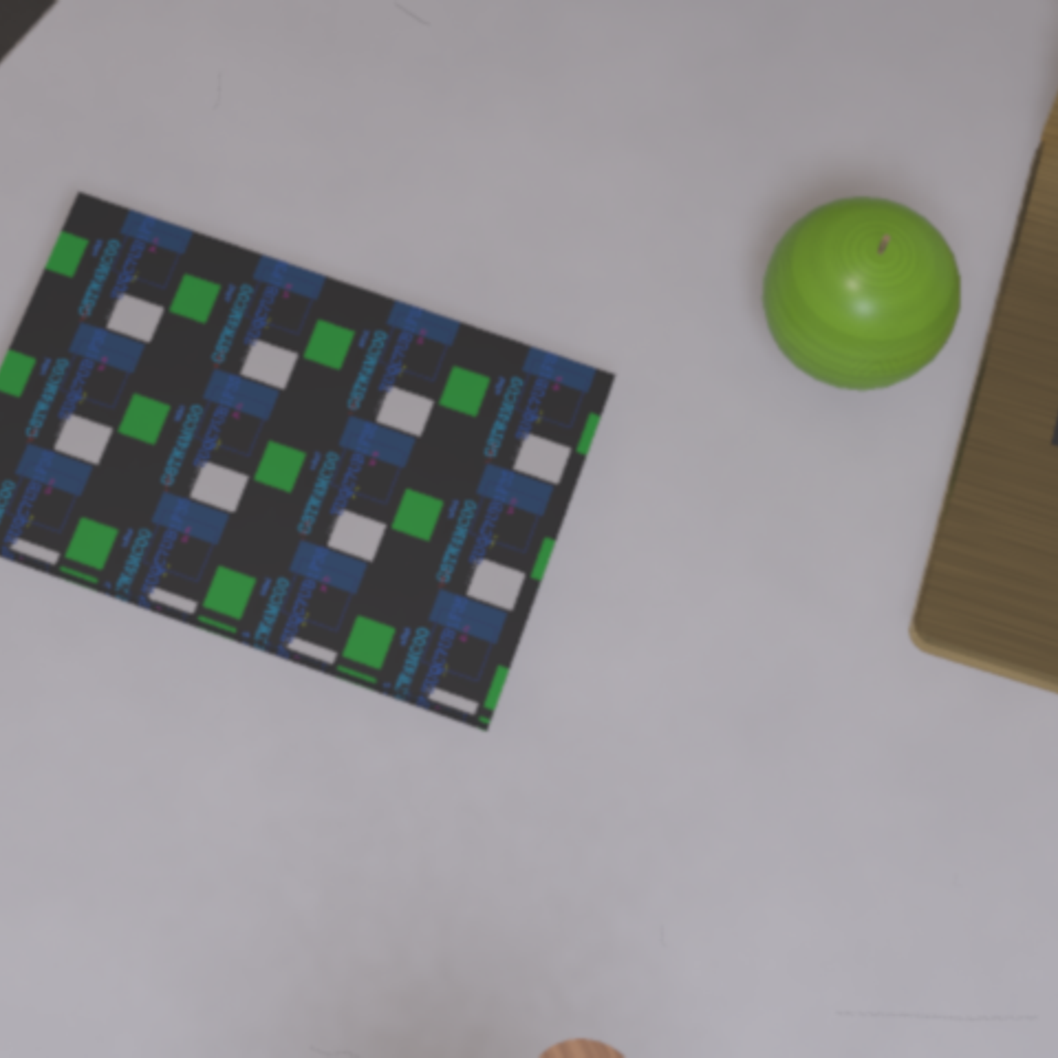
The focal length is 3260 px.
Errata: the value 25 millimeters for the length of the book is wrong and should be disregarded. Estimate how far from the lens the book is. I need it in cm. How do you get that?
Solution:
Physical size ≈ 21.3 cm
Opposite edges: (4, 357), (550, 552)
Apparent size = √((550 - 4)² + (552 - 357)²) = 580 px
Depth = focal length · physical size / apparent size = 3260 · 21.3 / 580 = 119.7 cm
